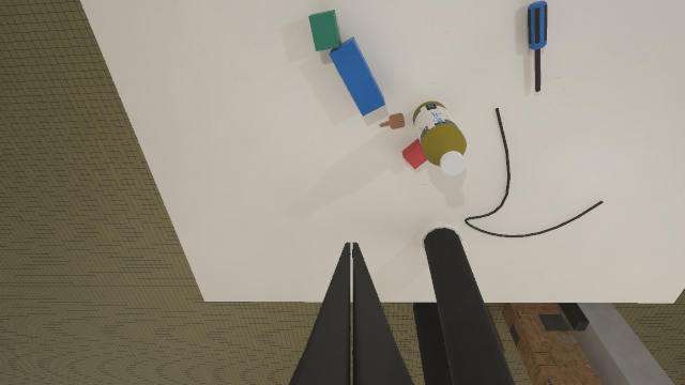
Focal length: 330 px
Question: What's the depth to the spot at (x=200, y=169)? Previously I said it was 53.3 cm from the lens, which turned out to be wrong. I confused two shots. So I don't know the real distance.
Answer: 66.7 cm

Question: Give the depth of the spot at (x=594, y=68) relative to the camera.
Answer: 53.1 cm

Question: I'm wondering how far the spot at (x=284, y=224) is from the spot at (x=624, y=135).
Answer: 66.4 cm

